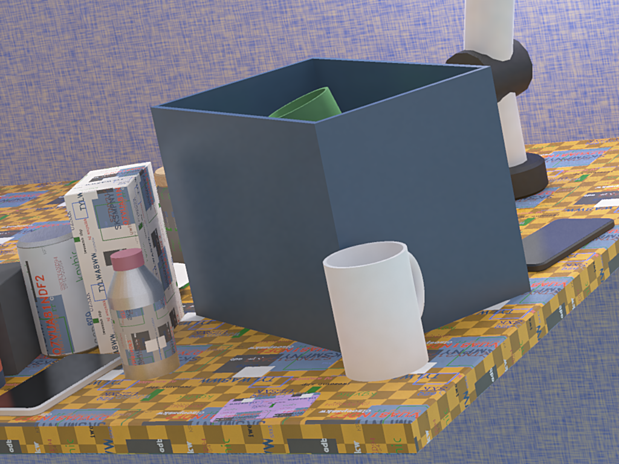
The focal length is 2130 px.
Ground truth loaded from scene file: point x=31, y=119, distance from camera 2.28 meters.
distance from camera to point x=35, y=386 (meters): 1.54
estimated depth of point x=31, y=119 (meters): 2.28
